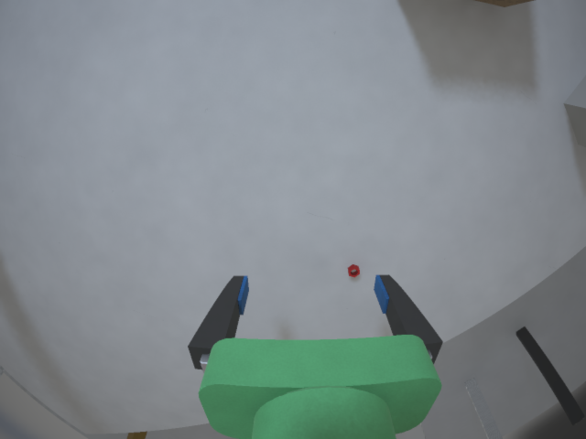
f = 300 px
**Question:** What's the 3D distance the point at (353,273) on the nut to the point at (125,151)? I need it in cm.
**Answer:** 21.6 cm

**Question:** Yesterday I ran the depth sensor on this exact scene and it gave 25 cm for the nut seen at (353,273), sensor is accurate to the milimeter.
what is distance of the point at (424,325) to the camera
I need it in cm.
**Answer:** 13.6 cm

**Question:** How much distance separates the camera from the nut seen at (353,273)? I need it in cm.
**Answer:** 25 cm

